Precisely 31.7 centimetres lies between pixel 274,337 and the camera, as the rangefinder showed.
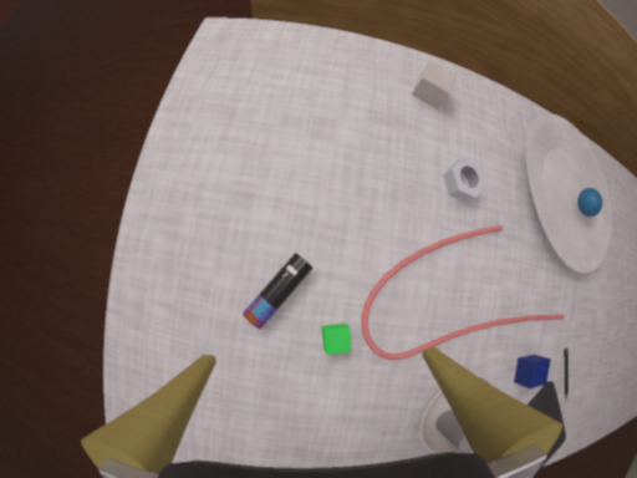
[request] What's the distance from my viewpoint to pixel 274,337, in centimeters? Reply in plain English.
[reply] The depth is 31.7 centimetres.
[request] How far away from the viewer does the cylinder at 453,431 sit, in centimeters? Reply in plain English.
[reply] 26.8 centimetres.
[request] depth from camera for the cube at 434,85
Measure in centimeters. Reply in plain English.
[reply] Depth: 33.4 centimetres.
